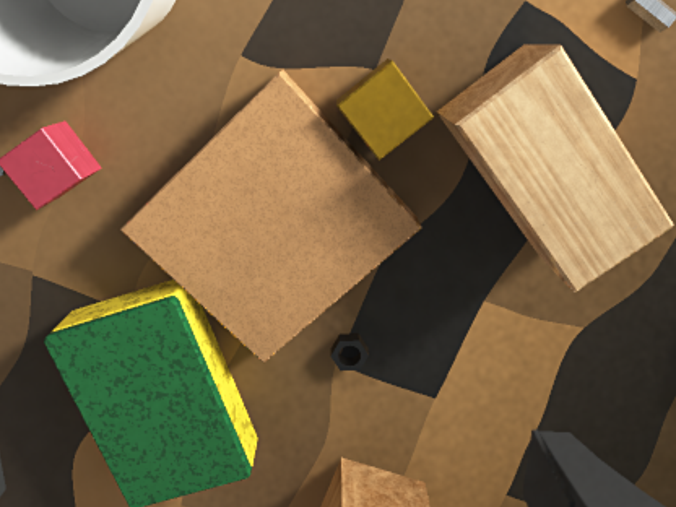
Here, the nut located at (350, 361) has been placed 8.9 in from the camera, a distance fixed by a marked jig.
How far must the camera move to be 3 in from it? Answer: 5.9 in
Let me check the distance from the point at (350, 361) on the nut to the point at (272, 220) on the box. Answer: around 2.4 in
